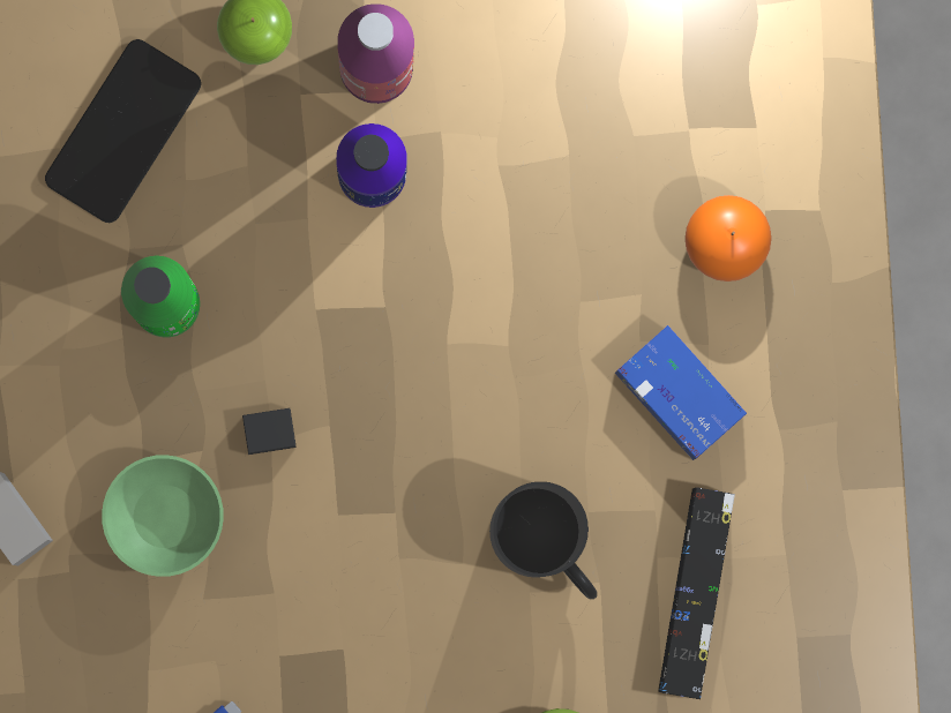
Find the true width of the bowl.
That'd be about 0.11 metres.
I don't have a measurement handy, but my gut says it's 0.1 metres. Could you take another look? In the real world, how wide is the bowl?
Roughly 0.11 metres.
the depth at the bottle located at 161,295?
2.73 metres from the camera.
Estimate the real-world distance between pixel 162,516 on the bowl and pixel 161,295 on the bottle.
I get 0.25 metres.
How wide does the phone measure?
0.07 metres or so.
